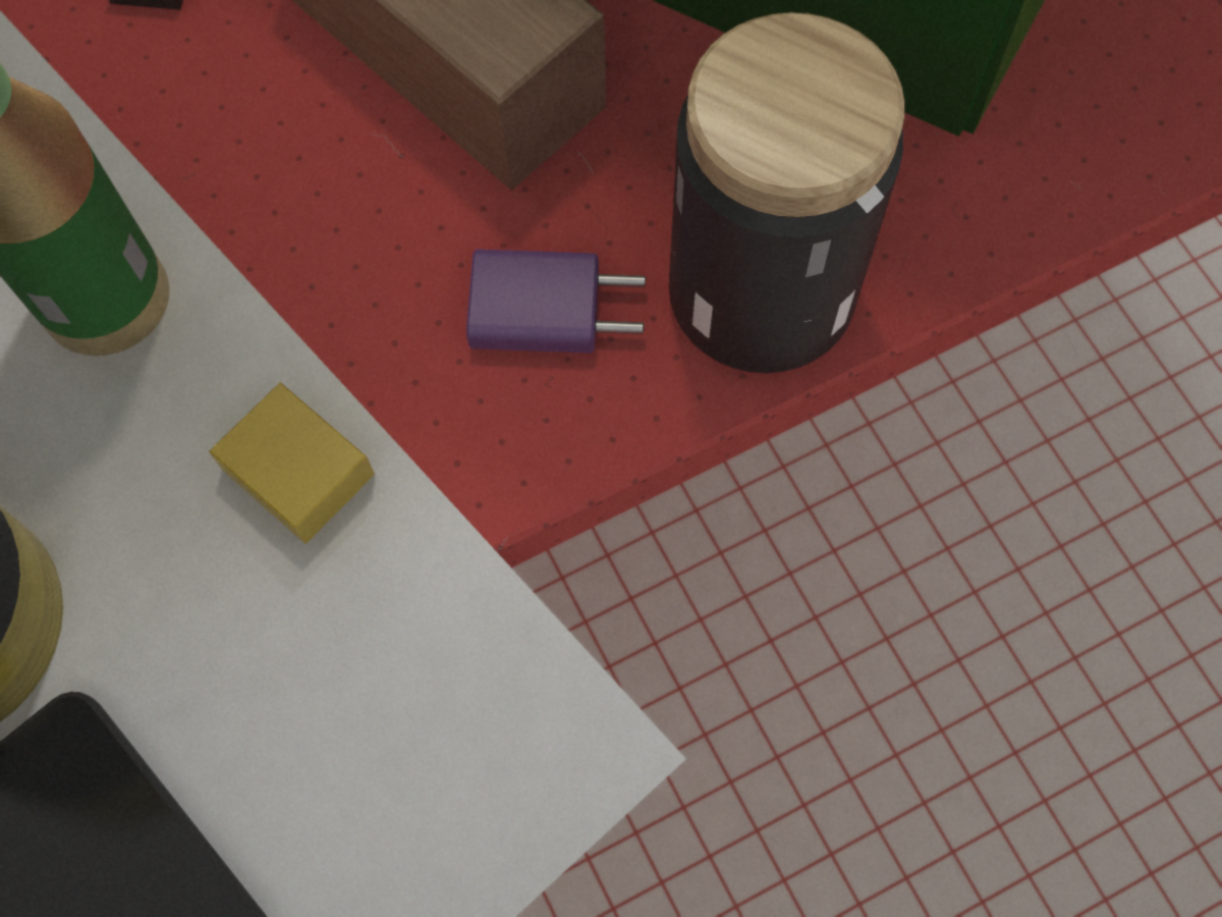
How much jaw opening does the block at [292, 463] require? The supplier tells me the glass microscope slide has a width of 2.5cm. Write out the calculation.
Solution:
Distance from the camera ≈ 52.7 cm
Opposite edges: (244, 418), (342, 506)
Size in pixels = √((342 − 244)² + (506 − 418)²) = 132 px
Focal length ≈ 1510 px
Real size = distance from the camera × size in pixels ÷ focal length = 52.7 × 132 ÷ 1510 = 4.6 cm
